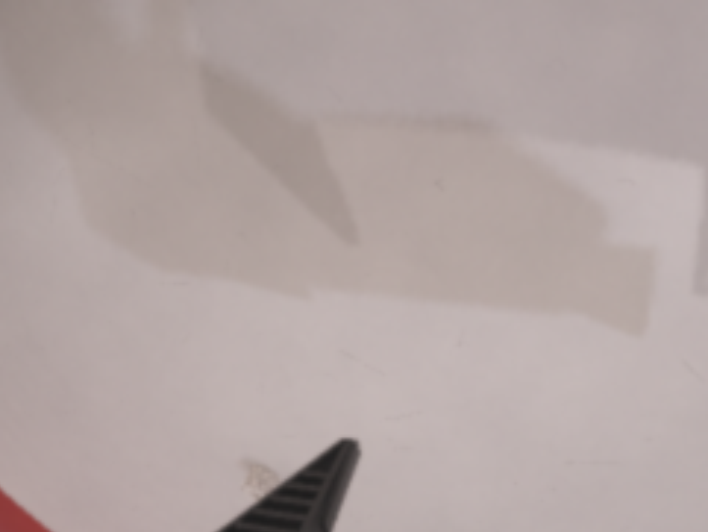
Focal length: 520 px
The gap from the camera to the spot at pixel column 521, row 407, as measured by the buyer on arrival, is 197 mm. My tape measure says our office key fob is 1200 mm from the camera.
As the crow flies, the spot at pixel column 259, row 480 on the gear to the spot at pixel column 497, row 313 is 208 mm.
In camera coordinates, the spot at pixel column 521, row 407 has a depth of 197 mm.
